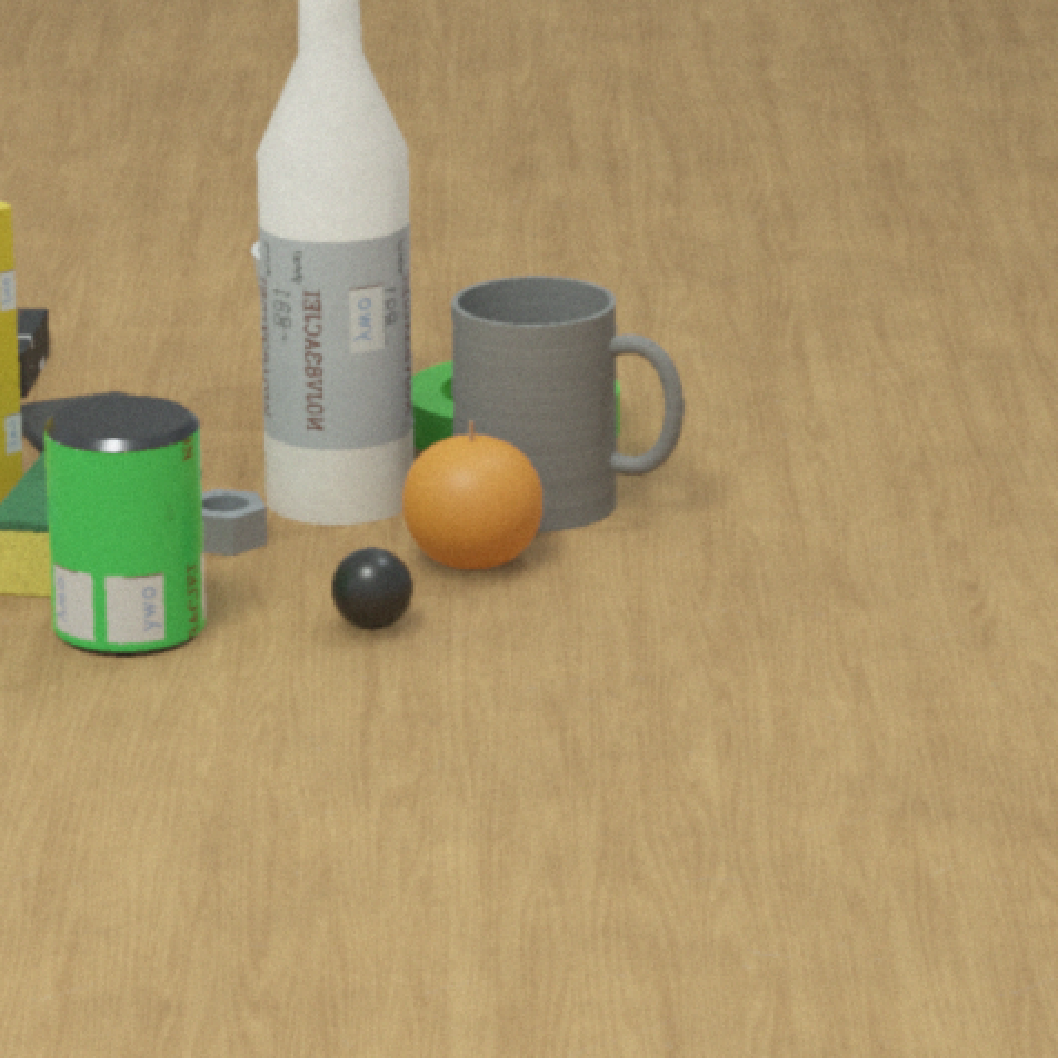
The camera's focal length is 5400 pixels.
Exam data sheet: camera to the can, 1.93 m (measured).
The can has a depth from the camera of 1.93 m.
